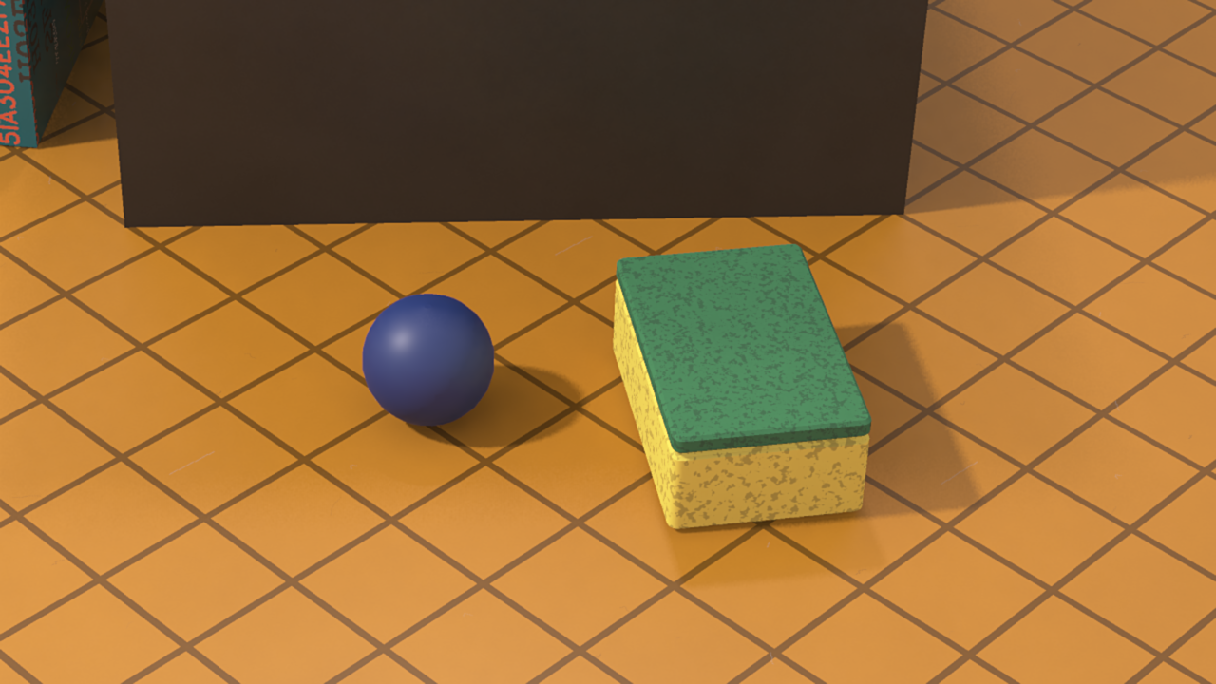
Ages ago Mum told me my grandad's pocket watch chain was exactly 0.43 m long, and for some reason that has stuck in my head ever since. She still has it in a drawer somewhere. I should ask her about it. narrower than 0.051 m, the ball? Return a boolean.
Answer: True
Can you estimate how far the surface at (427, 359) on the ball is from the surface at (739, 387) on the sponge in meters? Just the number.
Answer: 0.092
